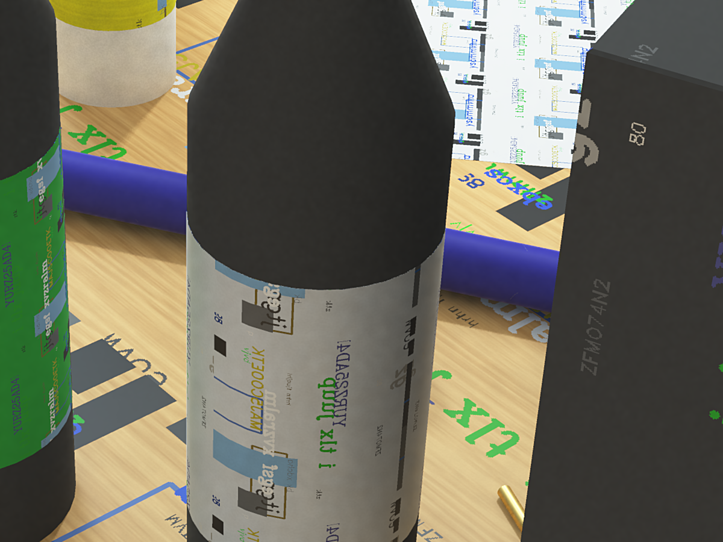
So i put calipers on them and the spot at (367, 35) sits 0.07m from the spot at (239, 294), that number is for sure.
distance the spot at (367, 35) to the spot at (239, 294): 0.07m.
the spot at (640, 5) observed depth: 0.341m.
